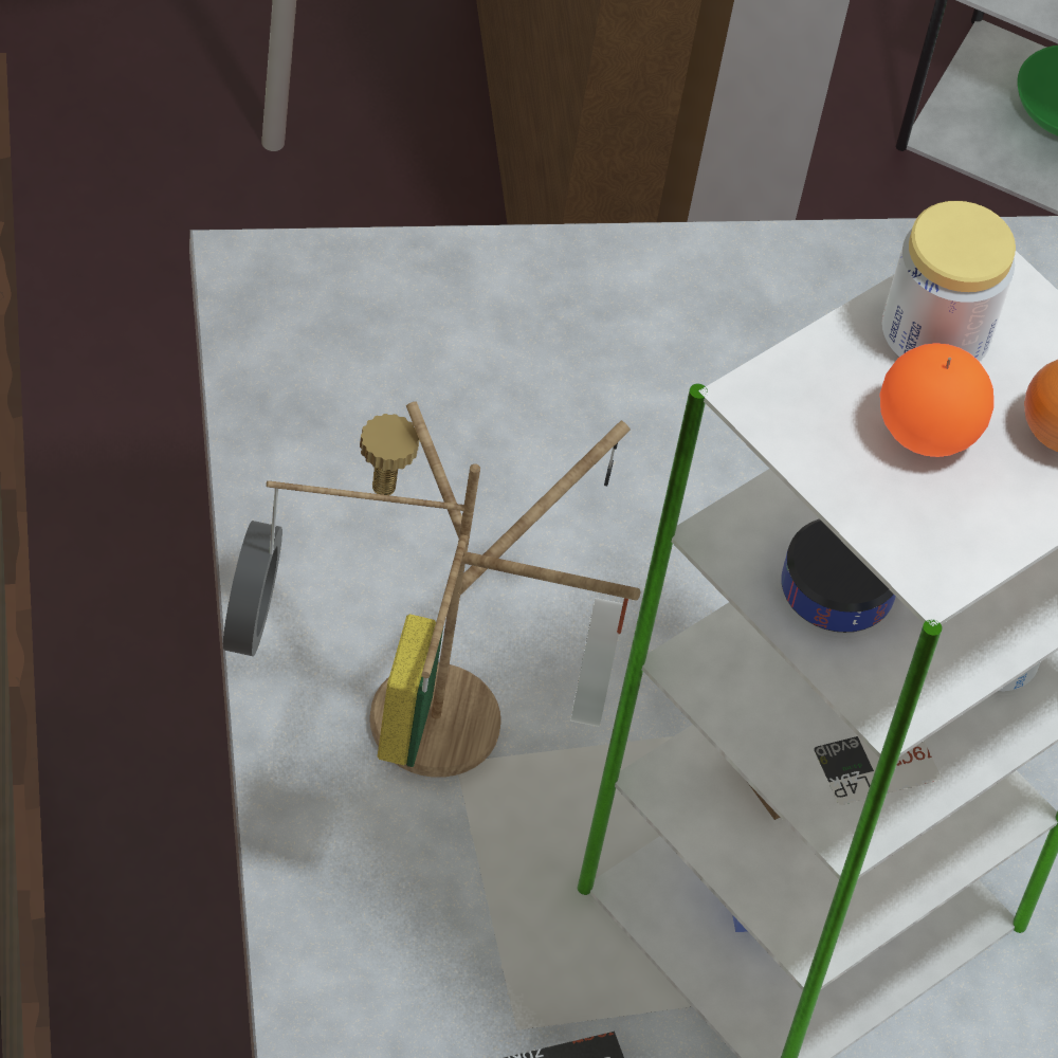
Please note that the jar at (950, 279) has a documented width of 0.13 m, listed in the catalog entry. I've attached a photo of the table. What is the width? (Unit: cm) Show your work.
Physical span = 13.0 cm (given)
No estimate is needed, so the answer is 13.0 cm.
